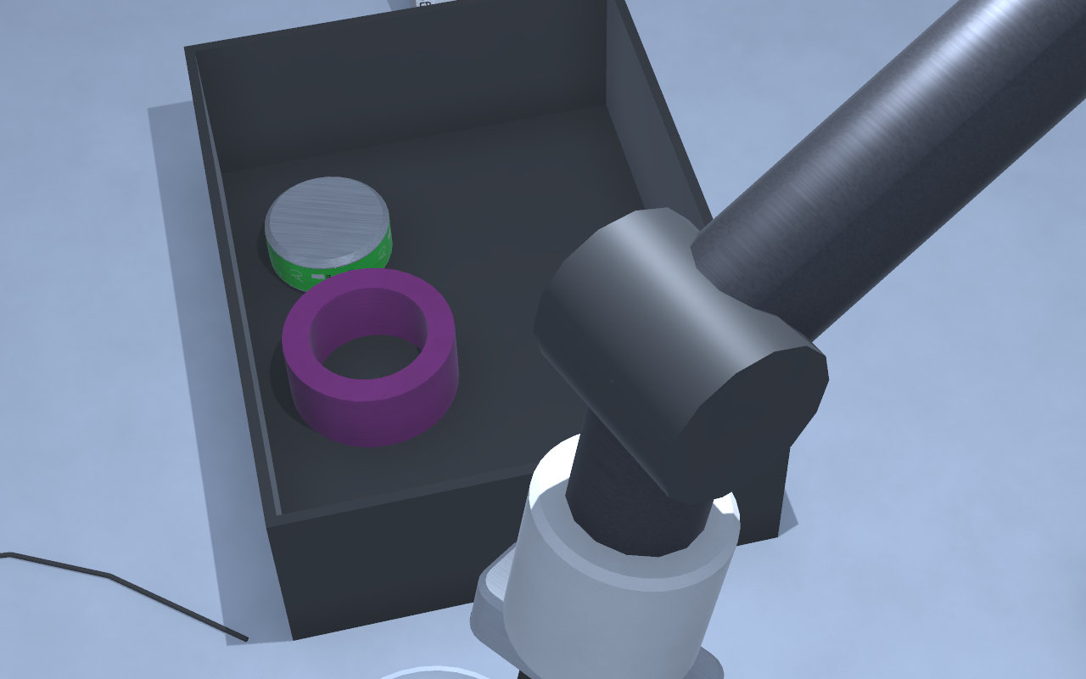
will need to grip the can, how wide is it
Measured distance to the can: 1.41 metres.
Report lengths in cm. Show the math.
Depth = 141.0 cm (as stated)
Endpoints: (268, 247), (388, 210)
Size in the image = √((388 − 268)² + (247 − 210)²) = 126 px
Focal length ≈ 1880 px
Actual size = depth × size in the image / focal length = 141.0 × 126 / 1880 = 9.4 cm
